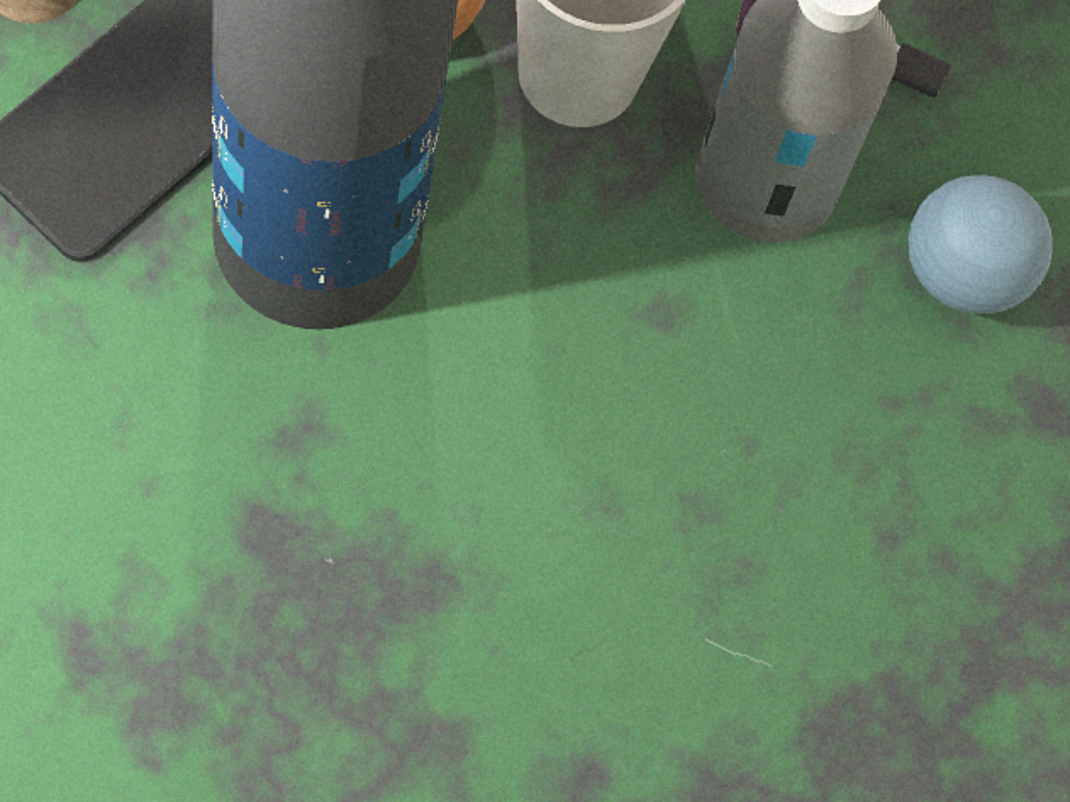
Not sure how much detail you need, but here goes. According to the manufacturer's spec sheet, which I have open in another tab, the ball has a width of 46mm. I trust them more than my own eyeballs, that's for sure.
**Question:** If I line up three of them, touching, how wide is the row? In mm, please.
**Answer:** 138mm

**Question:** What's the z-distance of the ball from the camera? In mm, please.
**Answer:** Approx. 940mm

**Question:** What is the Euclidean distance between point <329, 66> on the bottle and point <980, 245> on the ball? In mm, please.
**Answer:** Approx. 265mm

